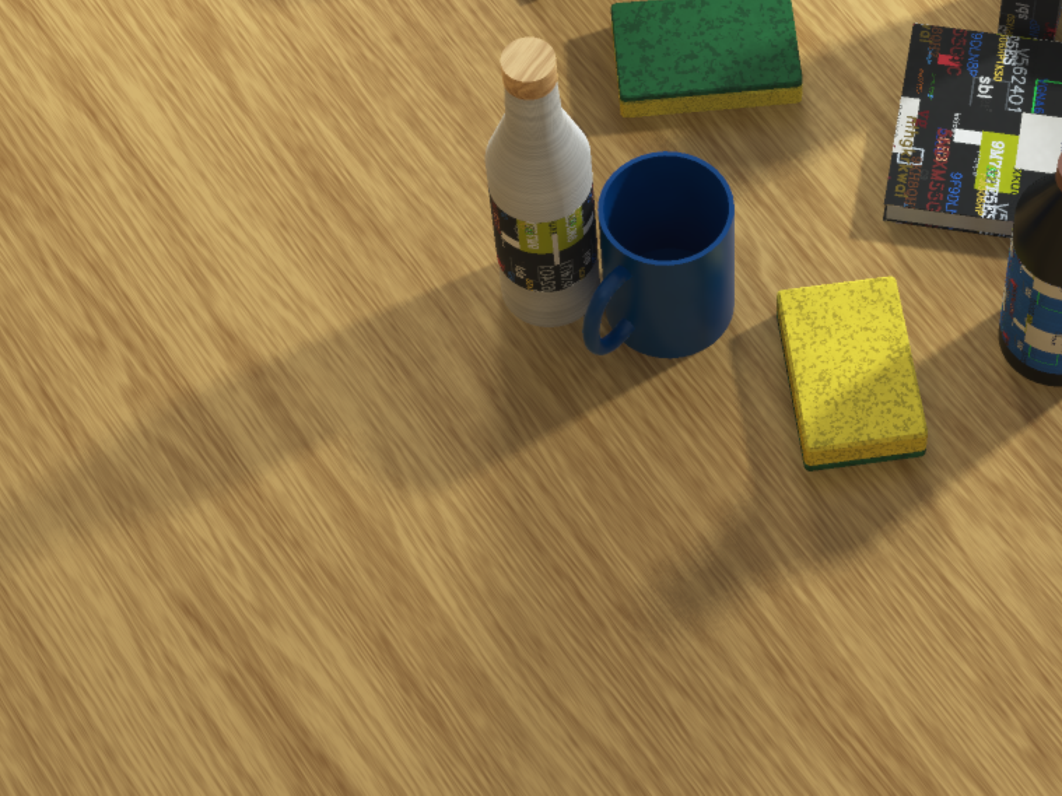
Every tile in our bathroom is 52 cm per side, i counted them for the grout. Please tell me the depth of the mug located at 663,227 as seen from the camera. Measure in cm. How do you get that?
Actual size: about 12.5 cm
Endpoints: (656, 357), (666, 151)
Size in the image = sqrt((666 - 656)^2 + (357 - 151)^2) = 206 px
Focal length: about 2970 px
Depth = focal length * actual size / size in the image = 2970 * 12.5 / 206 = 180.2 cm
